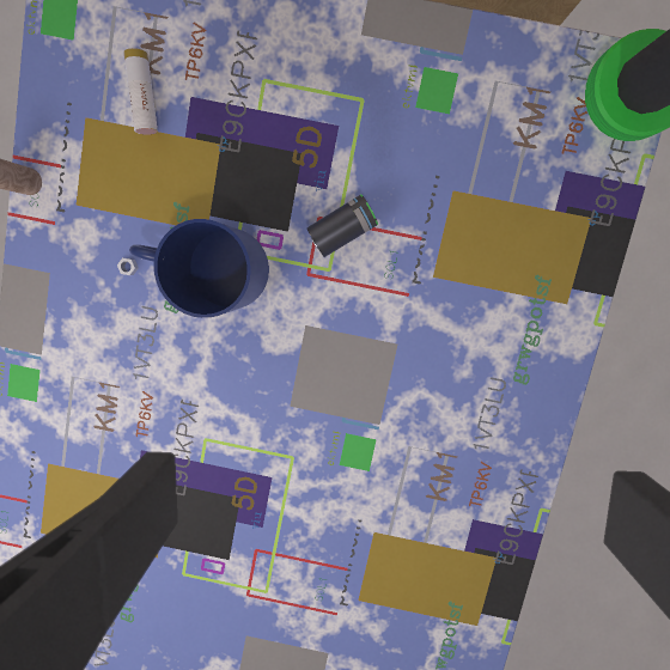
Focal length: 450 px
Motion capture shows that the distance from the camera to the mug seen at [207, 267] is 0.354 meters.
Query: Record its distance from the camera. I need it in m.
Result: 0.354 meters
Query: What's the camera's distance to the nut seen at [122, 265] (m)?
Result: approx. 0.356 meters
